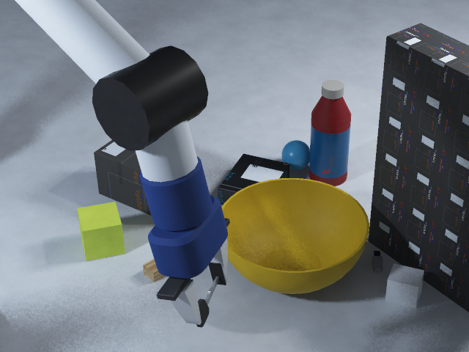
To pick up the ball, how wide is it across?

0.04 m

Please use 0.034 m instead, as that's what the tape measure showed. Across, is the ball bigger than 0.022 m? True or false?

true

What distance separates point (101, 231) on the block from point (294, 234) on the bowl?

0.211 m

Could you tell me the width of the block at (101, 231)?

0.043 m

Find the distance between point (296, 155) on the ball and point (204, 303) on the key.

0.369 m

